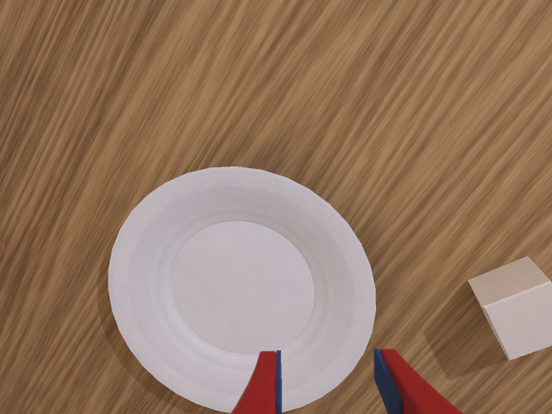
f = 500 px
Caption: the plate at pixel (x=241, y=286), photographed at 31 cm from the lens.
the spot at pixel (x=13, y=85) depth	29.8 cm
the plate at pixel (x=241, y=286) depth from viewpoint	31 cm
